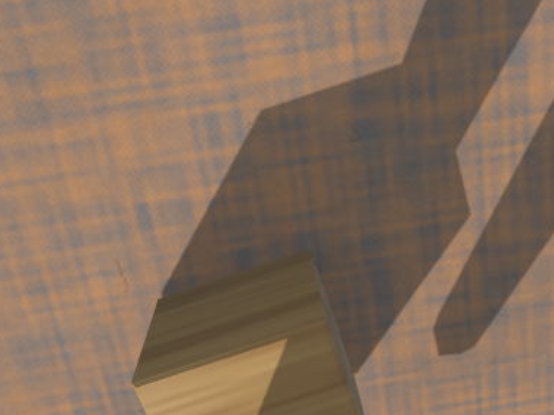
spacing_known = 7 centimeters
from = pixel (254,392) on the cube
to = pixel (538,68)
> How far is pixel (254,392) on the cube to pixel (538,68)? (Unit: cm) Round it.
7 centimeters
